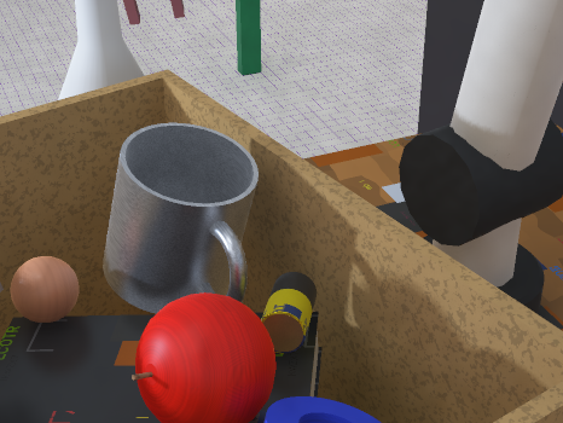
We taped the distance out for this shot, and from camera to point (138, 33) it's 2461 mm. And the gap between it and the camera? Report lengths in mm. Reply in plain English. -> From what you told me, 2461 mm.
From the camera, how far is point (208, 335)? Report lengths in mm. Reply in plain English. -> Depth: 352 mm.
